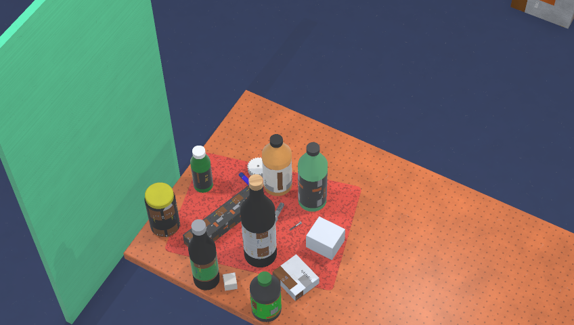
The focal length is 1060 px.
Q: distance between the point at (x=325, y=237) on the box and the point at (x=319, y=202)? 0.11 m
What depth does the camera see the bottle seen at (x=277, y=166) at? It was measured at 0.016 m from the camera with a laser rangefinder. Roughly 2.44 m. The 0.016 m figure must have the wrong number or unit.
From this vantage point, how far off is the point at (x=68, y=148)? 2.6 m
